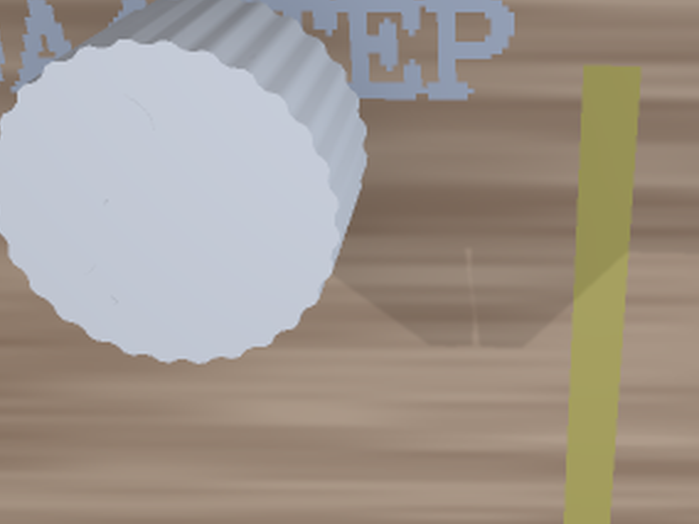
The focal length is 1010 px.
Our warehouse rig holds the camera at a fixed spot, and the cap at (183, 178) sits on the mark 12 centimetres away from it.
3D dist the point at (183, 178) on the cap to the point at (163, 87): 1 centimetre
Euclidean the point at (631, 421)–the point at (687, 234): 3 centimetres
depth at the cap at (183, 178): 12 centimetres
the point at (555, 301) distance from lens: 15 centimetres
